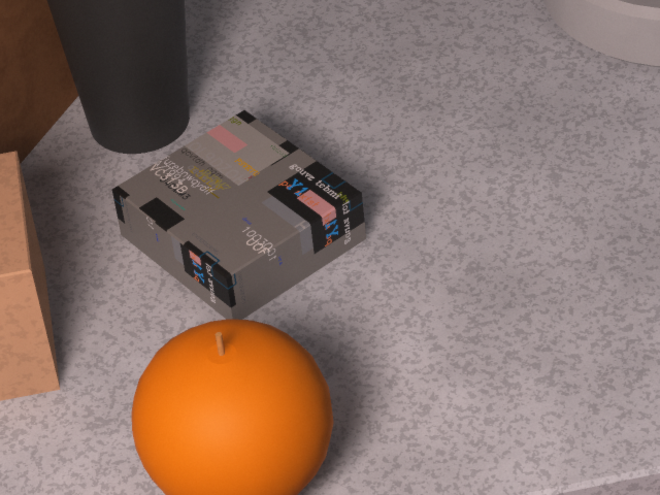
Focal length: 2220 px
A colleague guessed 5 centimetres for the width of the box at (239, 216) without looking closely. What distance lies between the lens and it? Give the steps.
Physical span ≈ 8.3 cm
Endpoints: (159, 265), (318, 162)
Span in the image = √((318 - 159)² + (265 - 162)²) = 189 px
Distance from the camera = focal length × physical span / span in the image = 2220 × 8.3 / 189 = 97.5 cm
